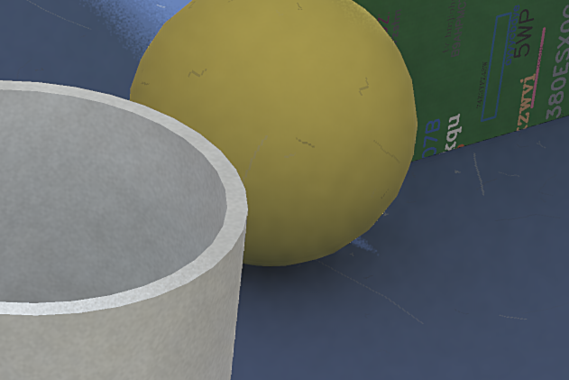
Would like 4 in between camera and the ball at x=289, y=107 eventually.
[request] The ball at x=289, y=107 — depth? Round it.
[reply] 20 in, roughly.
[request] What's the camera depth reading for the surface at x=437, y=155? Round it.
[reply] The camera is 23 in from the surface at x=437, y=155.
